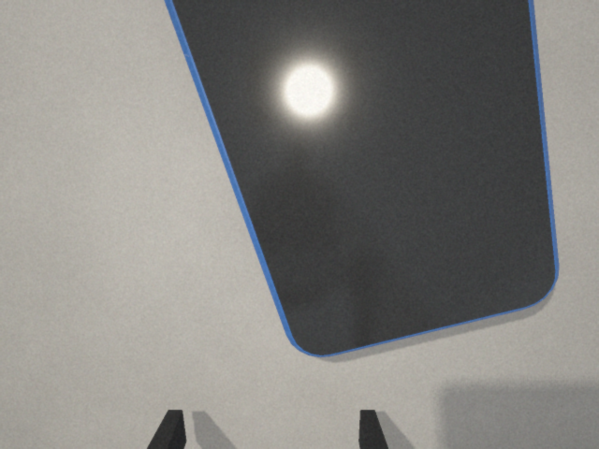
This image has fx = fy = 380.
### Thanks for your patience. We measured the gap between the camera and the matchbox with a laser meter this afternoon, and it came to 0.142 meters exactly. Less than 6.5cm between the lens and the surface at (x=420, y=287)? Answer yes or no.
no

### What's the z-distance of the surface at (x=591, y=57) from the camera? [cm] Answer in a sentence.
The camera sees the surface at (x=591, y=57) at a depth of 8.9cm.

